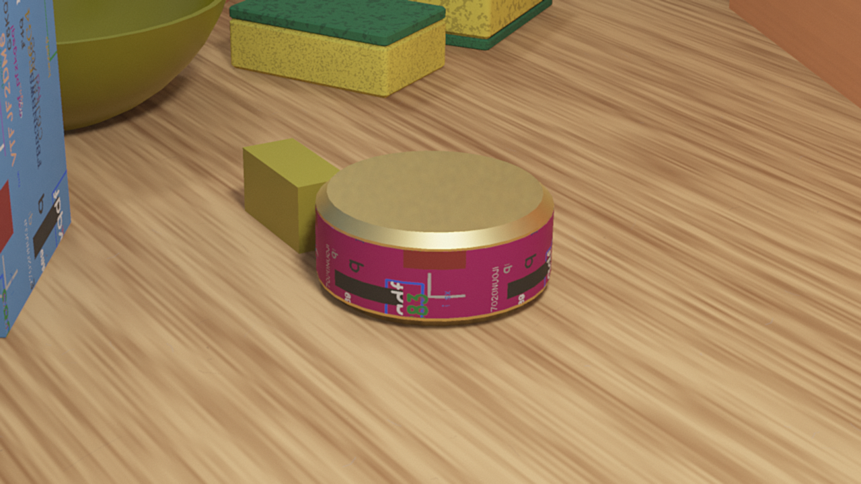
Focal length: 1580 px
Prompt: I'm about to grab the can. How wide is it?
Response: ~0.083 meters

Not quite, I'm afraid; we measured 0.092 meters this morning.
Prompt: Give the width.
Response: 0.092 meters

